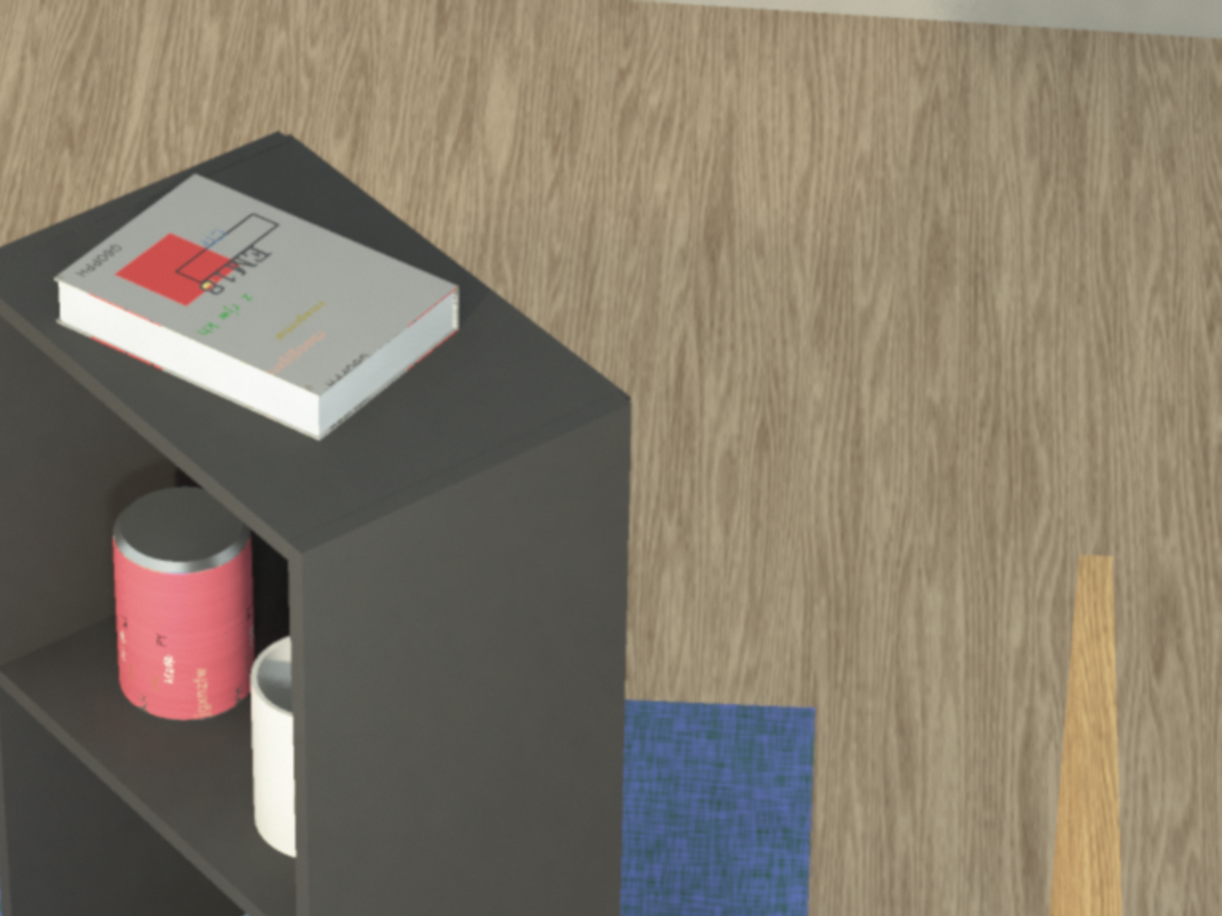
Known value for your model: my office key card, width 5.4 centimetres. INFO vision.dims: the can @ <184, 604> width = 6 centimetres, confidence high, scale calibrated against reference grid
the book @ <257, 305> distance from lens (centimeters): 251
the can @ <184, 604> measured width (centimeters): 6
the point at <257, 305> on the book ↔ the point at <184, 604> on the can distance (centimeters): 18
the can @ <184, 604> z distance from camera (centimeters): 263
